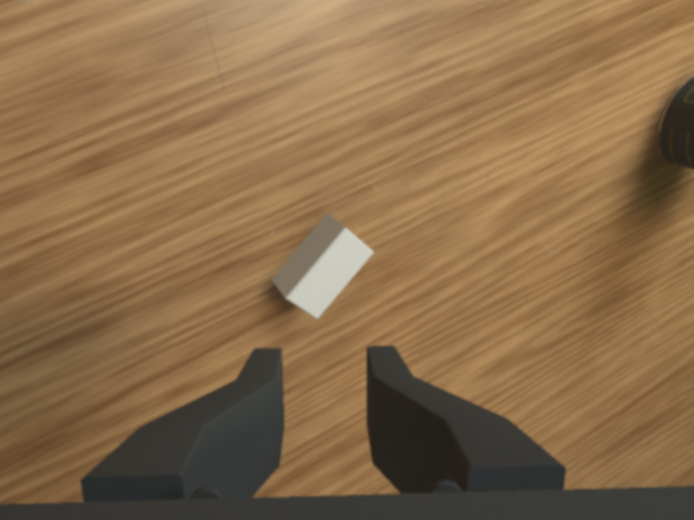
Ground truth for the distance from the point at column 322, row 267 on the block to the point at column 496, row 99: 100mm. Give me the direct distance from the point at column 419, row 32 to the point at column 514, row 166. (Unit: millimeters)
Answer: Approx. 76mm.
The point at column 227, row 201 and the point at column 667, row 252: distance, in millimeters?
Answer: Approx. 258mm.
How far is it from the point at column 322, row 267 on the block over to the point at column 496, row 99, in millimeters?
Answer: 100mm.
